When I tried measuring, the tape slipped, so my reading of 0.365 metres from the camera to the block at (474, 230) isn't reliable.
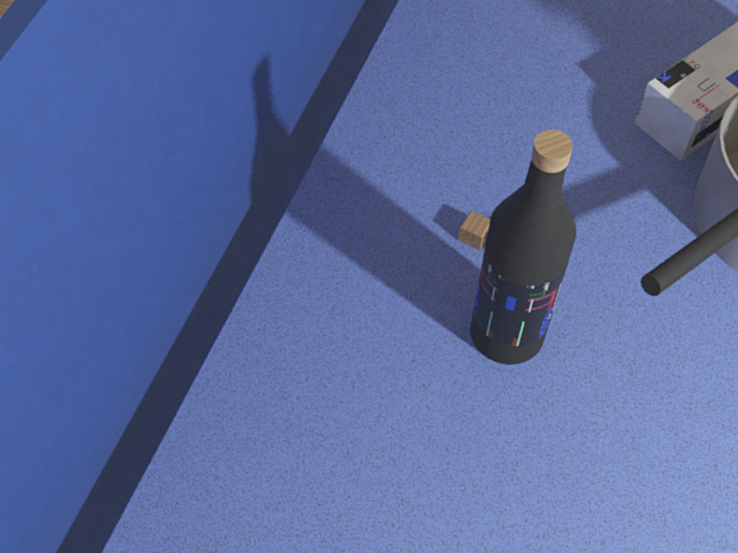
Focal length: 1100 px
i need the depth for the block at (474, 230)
Around 1.166 metres.
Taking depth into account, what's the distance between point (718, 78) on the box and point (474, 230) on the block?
Around 0.327 metres.
